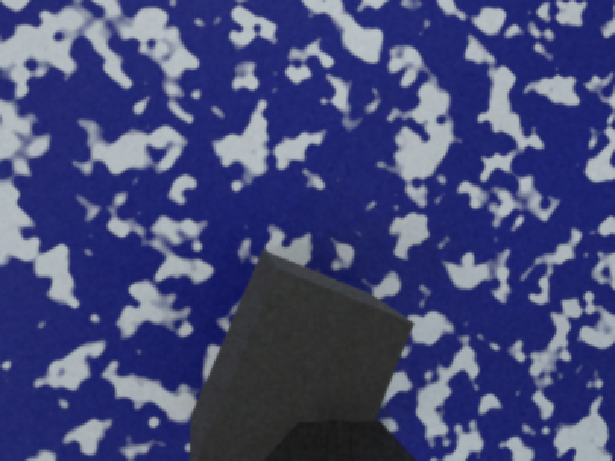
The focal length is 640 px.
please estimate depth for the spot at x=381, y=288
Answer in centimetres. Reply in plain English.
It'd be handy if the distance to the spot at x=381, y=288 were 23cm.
It's about 16.3cm away.
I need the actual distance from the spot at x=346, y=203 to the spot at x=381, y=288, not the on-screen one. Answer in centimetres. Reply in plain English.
Just about 2.3cm.
